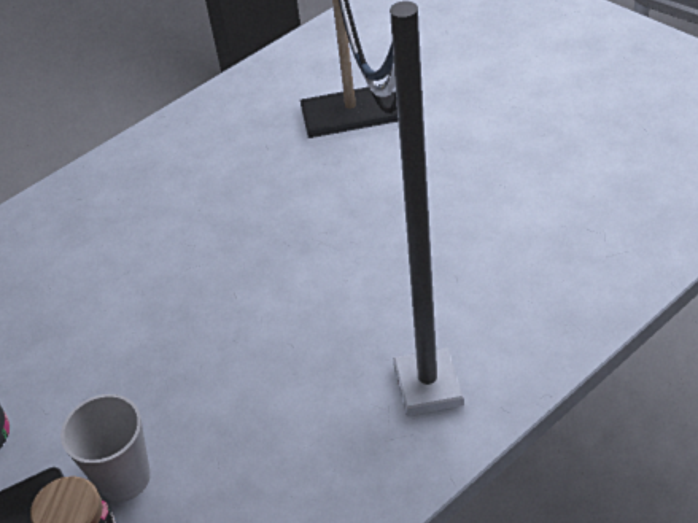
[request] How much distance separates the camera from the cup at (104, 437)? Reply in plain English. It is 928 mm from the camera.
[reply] It's 928 mm away.
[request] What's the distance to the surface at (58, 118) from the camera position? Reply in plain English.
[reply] Depth: 2583 mm.
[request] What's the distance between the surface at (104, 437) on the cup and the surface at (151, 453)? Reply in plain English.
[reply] Straight line: 50 mm.
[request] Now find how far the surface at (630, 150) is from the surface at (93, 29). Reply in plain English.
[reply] It comes to 2051 mm.
